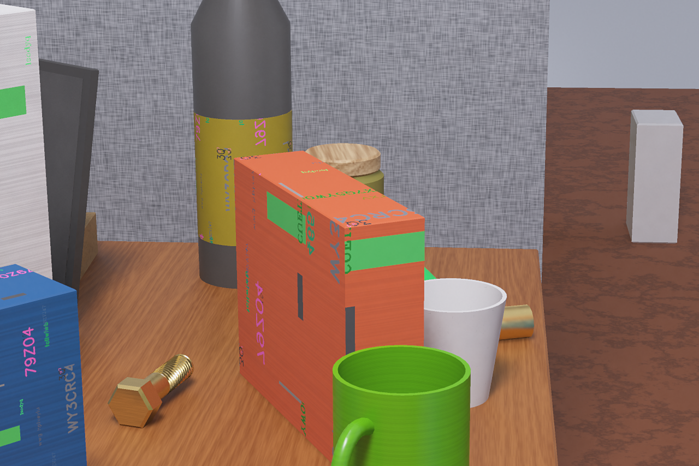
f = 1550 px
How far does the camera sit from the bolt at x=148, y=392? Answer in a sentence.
Seen from the camera, the bolt at x=148, y=392 lies at a depth of 108.9 centimeters.
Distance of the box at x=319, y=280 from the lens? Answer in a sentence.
The box at x=319, y=280 is at a depth of 101.4 centimeters.
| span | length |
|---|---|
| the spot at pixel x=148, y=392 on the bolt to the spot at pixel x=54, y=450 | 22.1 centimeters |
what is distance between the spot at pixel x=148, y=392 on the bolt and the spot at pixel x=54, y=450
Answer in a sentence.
The 3D distance between the spot at pixel x=148, y=392 on the bolt and the spot at pixel x=54, y=450 comes to 22.1 centimeters.
